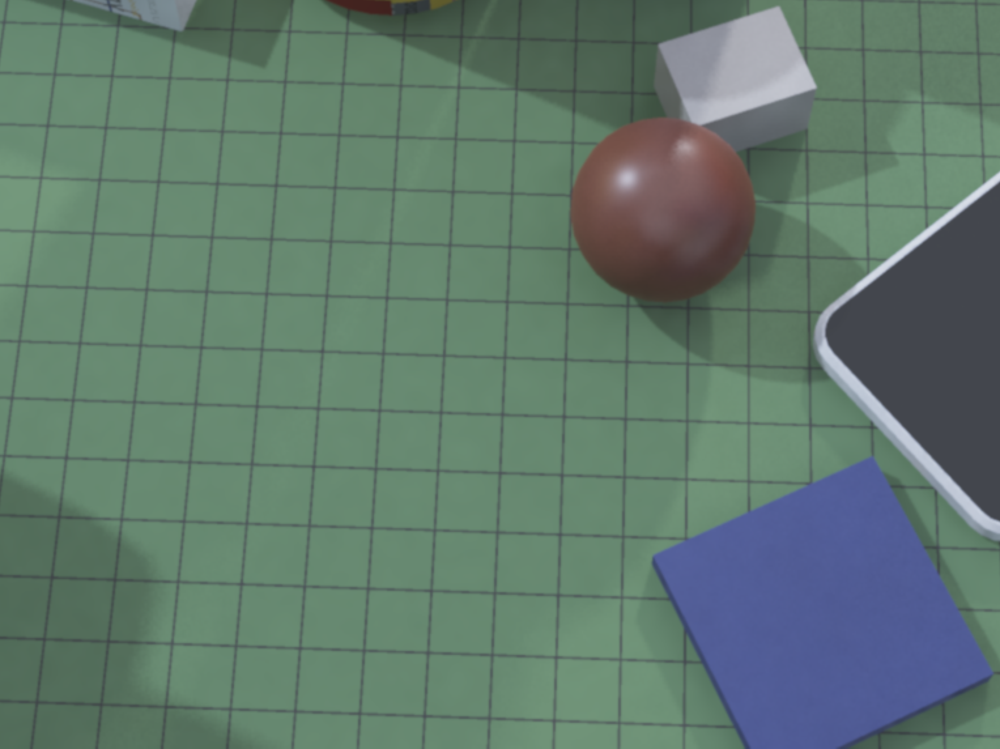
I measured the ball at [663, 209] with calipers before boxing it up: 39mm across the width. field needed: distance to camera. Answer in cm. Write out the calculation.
Real size ≈ 3.9 cm (from the question)
Endpoints: (571, 209), (754, 209)
Size in pixels = 754 - 571 = 183 px
Focal length ≈ 2480 px
Depth = focal length × real size / size in pixels = 2480 × 3.9 / 183 = 52.9 cm
